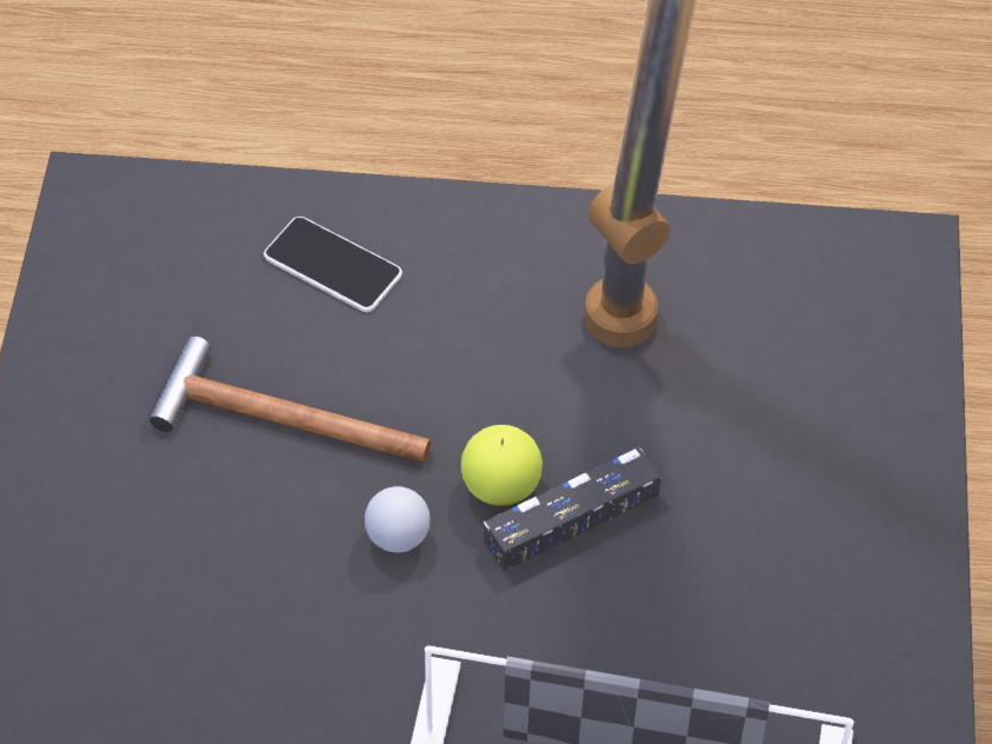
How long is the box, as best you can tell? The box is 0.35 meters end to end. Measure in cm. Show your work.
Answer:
Real size = 35.0 cm (from the question)
Answer: 35.0 cm
